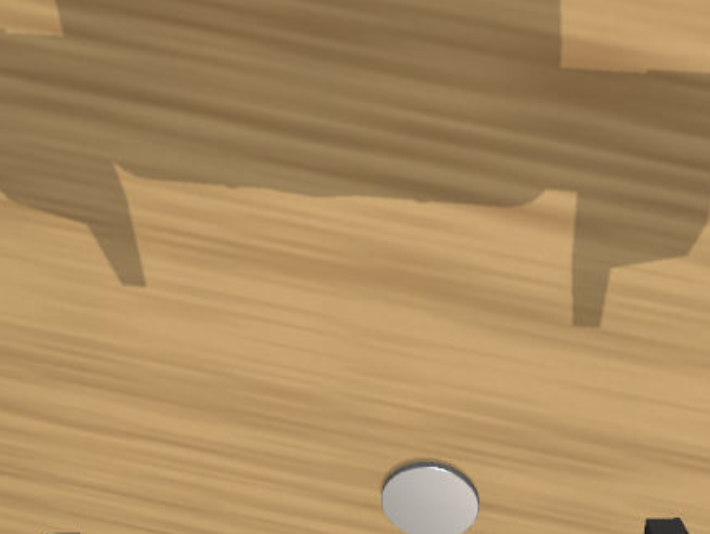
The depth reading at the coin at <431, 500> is 17.3cm.
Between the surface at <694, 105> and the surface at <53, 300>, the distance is 13.4cm.
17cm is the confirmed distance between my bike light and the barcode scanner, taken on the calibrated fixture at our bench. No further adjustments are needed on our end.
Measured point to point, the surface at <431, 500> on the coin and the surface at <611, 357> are 5.5cm apart.
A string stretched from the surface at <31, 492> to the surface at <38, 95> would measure 10.6cm.
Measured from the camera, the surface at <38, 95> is 14.6cm away.
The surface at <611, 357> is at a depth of 14.9cm.
